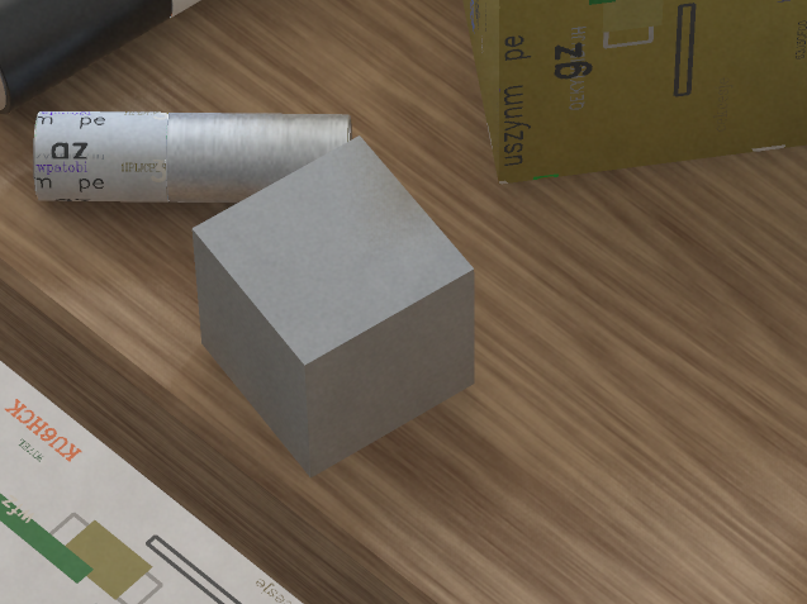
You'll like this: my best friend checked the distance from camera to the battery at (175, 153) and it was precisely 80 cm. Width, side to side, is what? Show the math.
Depth ≈ 80.0 cm (from the question)
Edge pixels: (191, 202), (192, 113)
Size in the image = sqrt((192 - 191)^2 + (202 - 113)^2) = 89 px
Focal length ≈ 5020 px
Real size = depth * size in the image / focal length = 80.0 * 89 / 5020 = 1.4 cm
